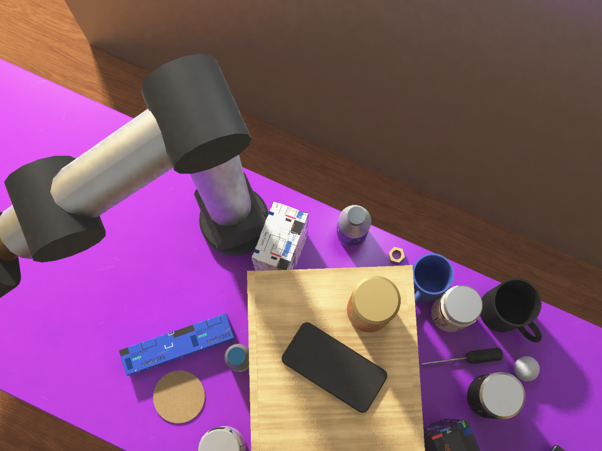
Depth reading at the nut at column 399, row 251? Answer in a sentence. I'd estimate 58.1 in.
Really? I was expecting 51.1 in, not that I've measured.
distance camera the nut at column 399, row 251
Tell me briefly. About 58.1 in from the camera.
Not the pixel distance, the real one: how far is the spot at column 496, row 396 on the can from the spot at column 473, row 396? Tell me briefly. Just about 2.2 in.
